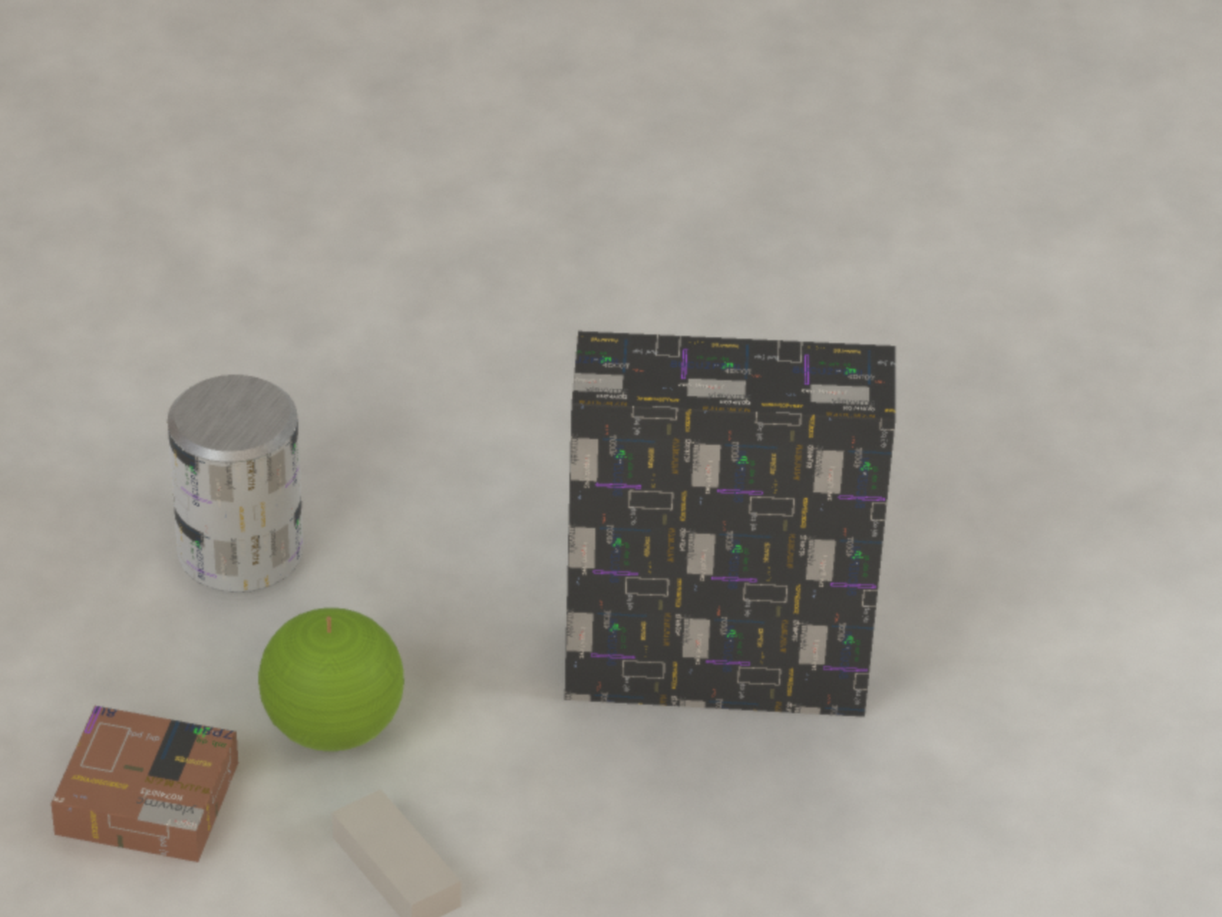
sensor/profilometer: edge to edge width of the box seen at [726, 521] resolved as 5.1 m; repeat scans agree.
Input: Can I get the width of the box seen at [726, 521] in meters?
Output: About 0.17 m, going by the photo. Is 5.1 m a typo?
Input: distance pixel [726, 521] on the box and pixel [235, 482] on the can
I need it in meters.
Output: about 0.29 m
